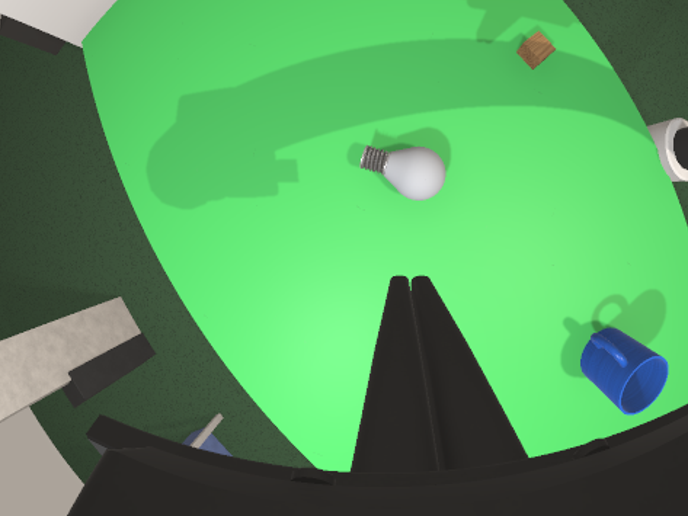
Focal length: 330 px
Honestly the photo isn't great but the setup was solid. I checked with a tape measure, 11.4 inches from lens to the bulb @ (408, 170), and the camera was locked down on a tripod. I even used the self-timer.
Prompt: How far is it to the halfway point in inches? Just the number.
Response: 5.7

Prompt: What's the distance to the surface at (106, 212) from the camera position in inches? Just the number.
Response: 59.8

